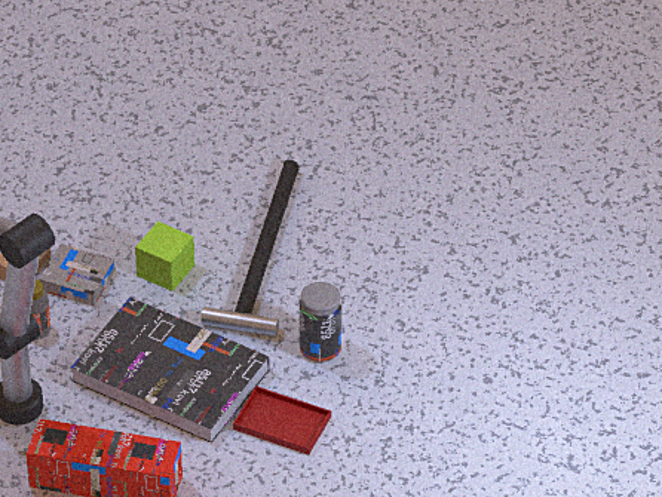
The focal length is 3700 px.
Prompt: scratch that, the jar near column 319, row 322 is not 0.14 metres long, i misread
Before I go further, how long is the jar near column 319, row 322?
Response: 0.12 metres

